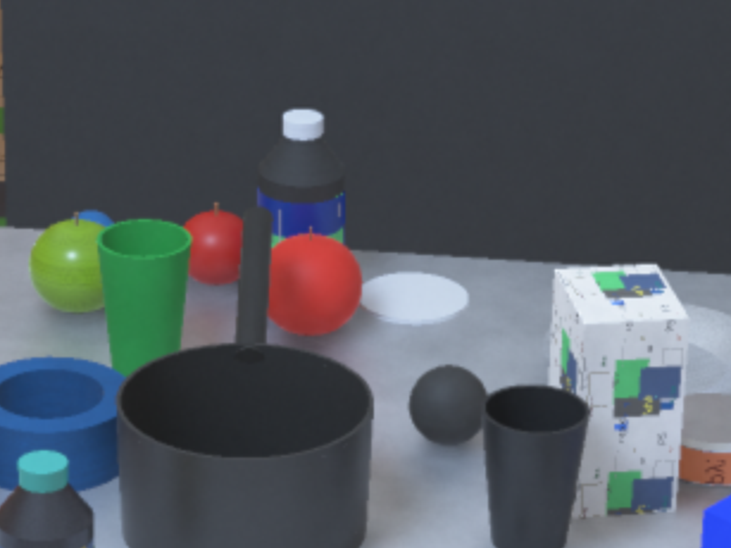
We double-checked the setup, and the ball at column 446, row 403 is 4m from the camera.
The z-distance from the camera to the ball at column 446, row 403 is 4m.
